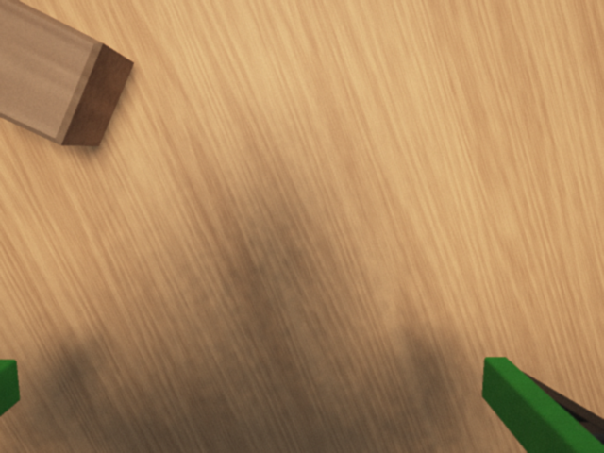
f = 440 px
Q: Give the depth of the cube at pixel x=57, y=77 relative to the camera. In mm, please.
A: 111mm.
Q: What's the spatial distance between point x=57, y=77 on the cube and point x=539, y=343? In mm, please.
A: 181mm.
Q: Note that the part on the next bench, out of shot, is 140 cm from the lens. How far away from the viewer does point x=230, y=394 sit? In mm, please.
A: 161mm.
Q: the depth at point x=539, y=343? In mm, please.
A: 166mm.
